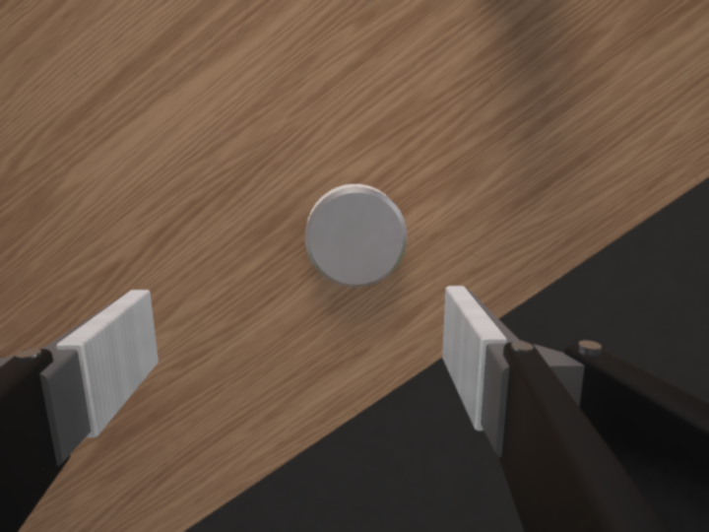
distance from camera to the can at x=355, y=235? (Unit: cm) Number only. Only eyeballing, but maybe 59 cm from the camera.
39
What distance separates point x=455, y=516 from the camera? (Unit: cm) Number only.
137
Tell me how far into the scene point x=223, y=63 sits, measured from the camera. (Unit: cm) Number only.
39
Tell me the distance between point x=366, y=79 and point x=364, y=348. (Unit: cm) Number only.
24
